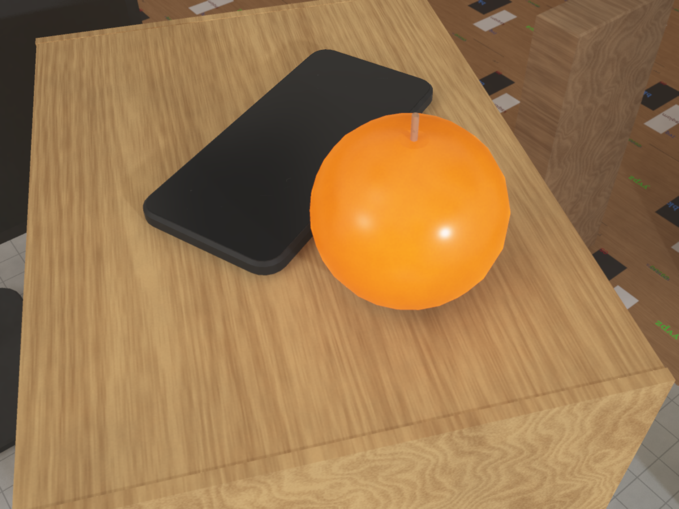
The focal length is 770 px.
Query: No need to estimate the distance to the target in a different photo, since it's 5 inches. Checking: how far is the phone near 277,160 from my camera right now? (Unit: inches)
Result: 13.7
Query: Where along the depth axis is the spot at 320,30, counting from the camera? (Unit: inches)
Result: 17.3
